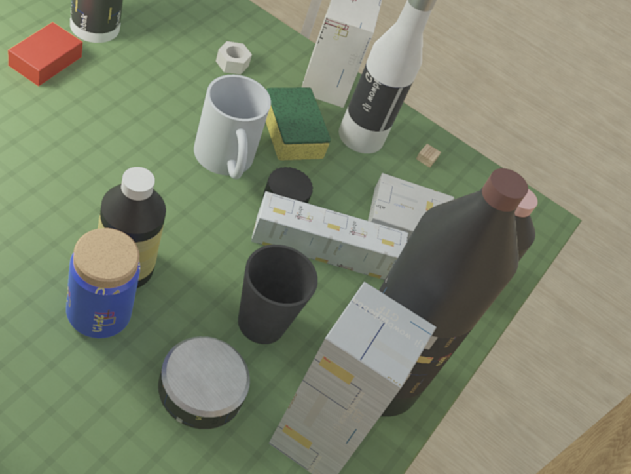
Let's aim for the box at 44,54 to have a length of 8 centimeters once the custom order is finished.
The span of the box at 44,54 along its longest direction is 8.4 centimeters.
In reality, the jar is 6.3 centimeters wide.
